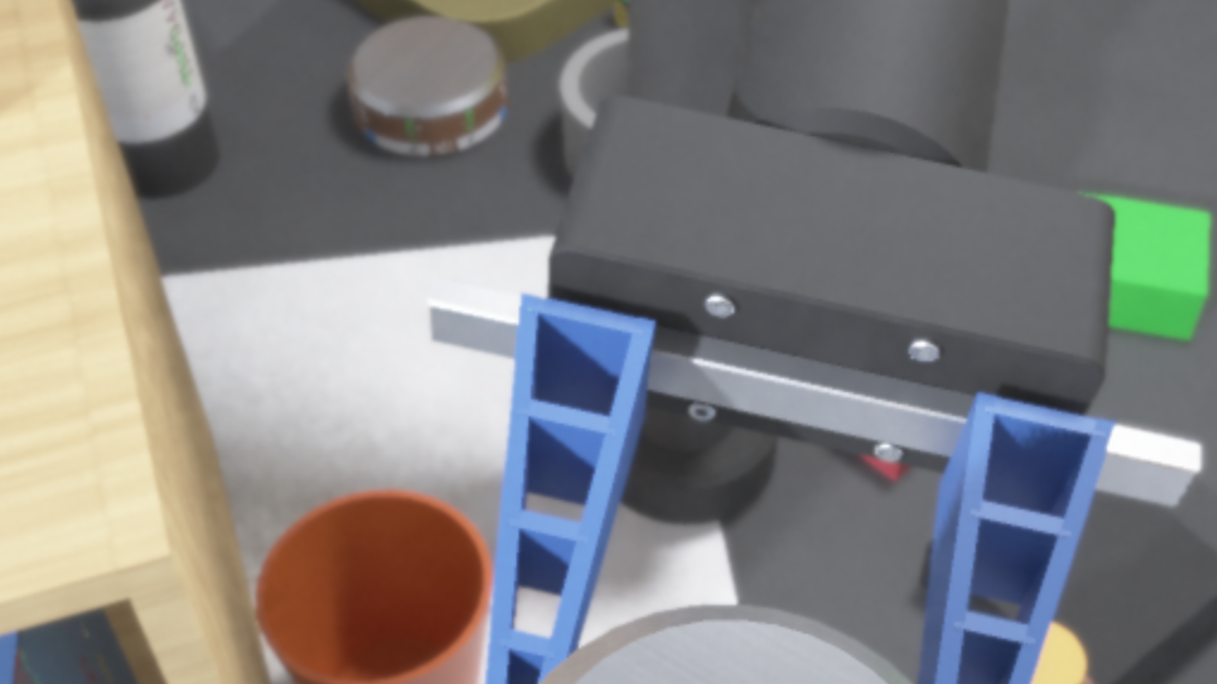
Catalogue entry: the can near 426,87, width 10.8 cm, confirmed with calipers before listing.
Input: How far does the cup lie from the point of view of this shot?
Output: 86.8 cm.
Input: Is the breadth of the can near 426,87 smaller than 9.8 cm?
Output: Nope.
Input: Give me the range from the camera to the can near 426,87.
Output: 112.3 cm.
